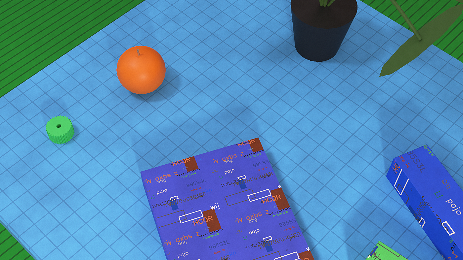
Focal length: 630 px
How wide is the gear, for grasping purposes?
approximately 0.032 m
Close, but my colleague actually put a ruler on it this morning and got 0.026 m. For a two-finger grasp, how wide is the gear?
0.026 m
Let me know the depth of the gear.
approximately 0.643 m
